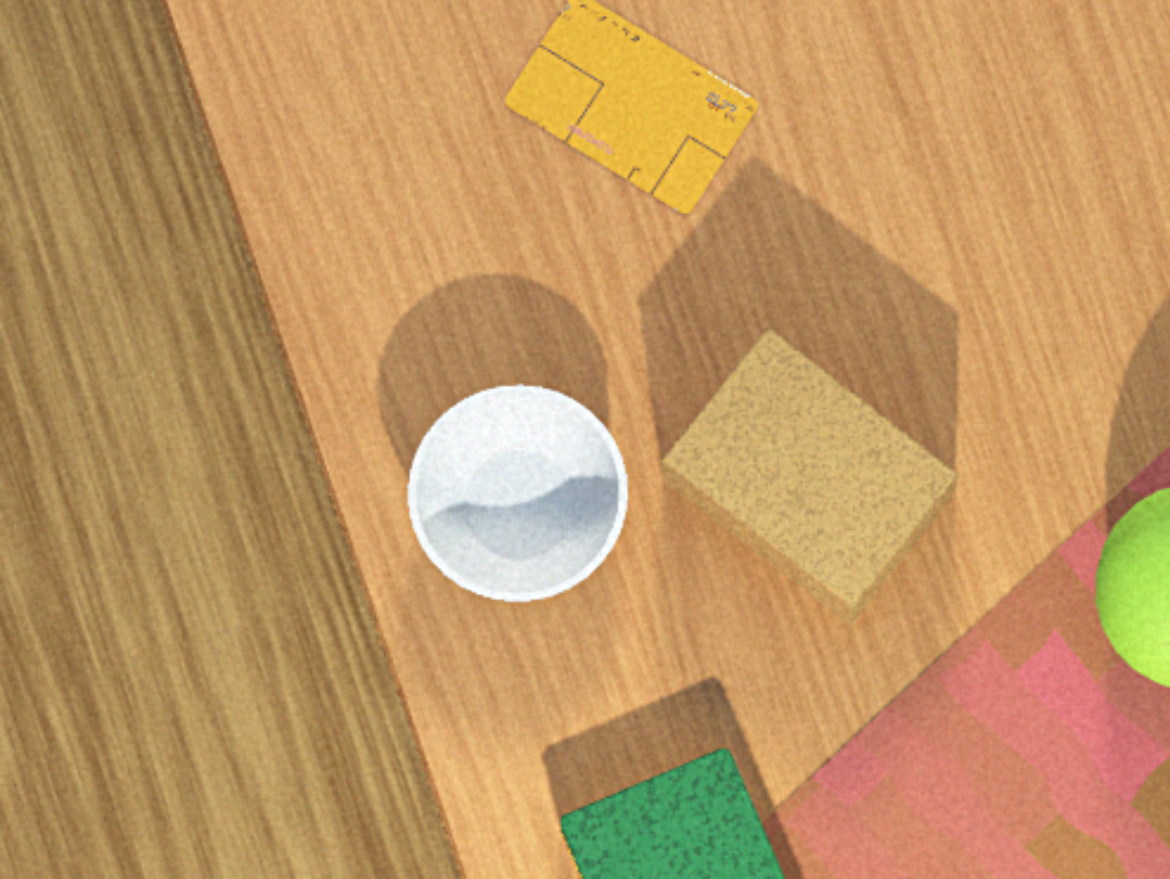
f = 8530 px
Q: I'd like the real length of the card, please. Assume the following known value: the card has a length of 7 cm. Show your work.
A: True span ~ 7.0 cm (as stated)
So the length is 7.0 cm.
